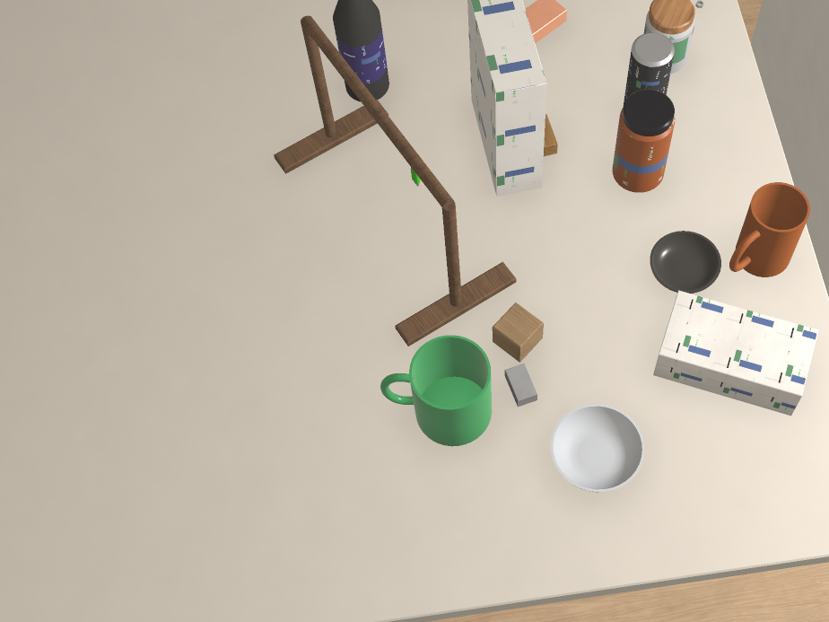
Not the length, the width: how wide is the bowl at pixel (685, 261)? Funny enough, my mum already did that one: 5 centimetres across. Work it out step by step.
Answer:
True size = 5.0 cm (given)
Answer: 5.0 cm
